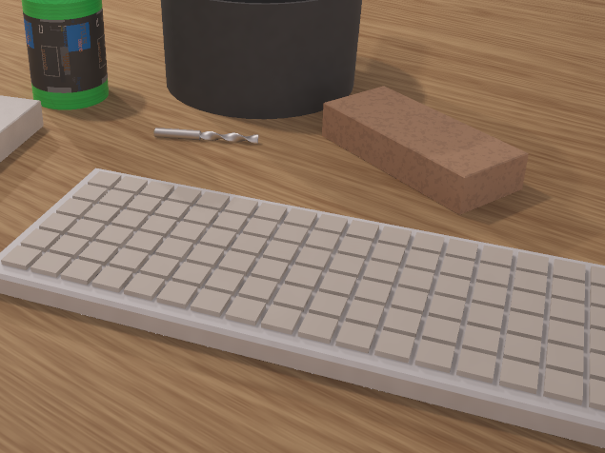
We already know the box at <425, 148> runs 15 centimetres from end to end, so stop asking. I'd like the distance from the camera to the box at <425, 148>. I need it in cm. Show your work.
True span = 15.0 cm (your figure)
Edges: (323, 104), (512, 192)
Span in pixels = sqrt((512 - 323)^2 + (192 - 104)^2) = 208 px
Focal length: about 840 px
Distance from the camera = focal length * true span / span in pixels = 840 * 15.0 / 208 = 60.6 cm
